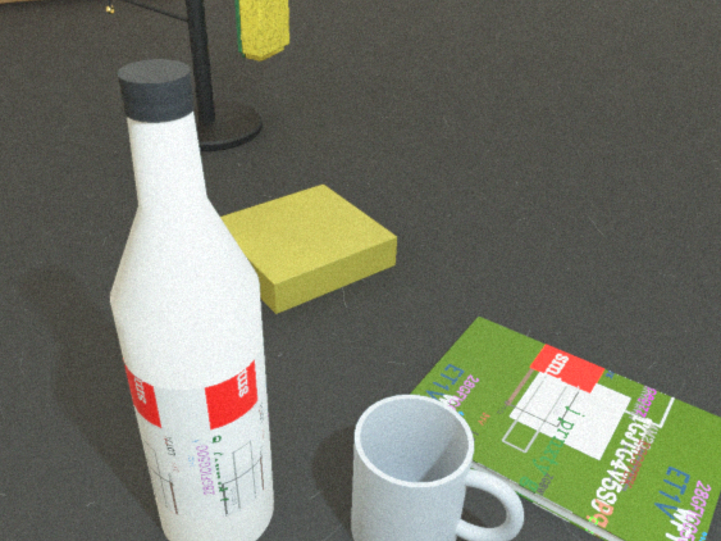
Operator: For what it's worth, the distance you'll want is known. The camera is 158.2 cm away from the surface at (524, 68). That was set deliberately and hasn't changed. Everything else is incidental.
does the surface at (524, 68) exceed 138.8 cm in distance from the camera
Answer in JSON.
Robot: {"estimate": true}
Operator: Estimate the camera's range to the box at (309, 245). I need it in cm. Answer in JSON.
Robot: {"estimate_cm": 87.4}
